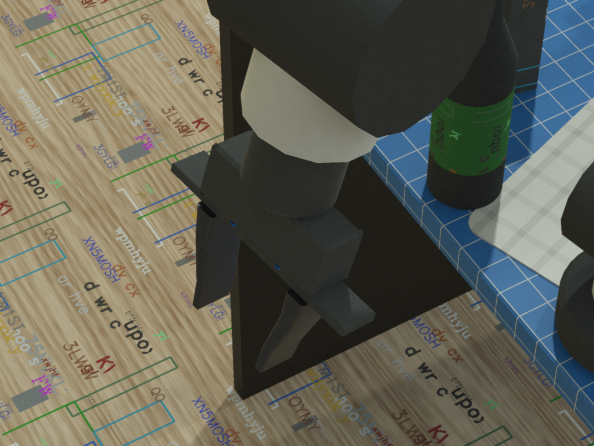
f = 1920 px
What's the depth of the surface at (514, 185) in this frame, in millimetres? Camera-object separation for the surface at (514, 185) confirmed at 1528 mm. 1528 mm
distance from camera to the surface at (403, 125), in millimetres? Roughly 865 mm
